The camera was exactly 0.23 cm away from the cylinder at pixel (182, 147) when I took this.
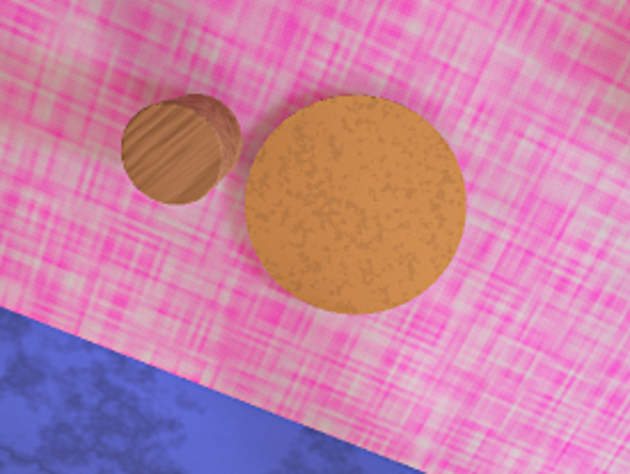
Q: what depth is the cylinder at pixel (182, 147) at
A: Roughly 25.6 cm. The 0.23 cm figure must have the wrong number or unit.
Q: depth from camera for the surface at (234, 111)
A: approximately 29.9 cm
